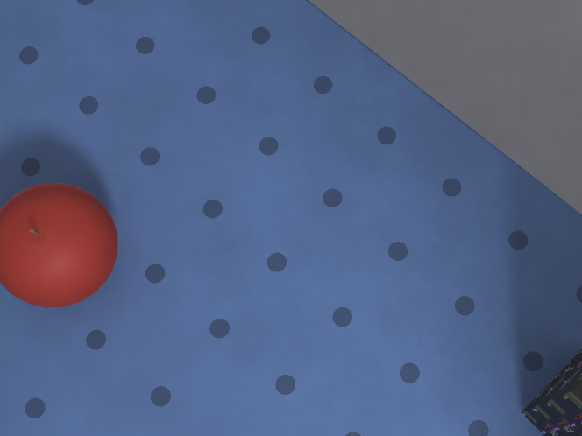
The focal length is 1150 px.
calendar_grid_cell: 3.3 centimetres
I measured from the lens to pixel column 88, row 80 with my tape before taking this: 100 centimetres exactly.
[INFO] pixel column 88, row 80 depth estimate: 100 centimetres.
